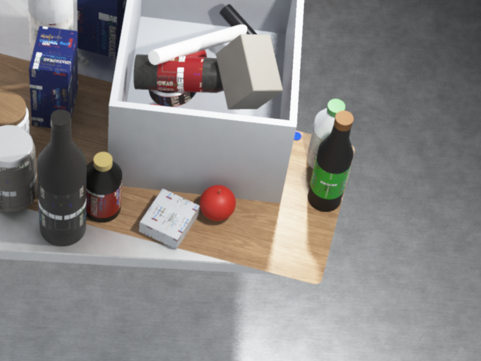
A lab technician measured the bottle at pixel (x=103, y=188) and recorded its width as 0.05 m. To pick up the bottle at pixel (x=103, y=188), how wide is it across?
0.05 m
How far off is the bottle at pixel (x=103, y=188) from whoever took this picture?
Roughly 1.96 m
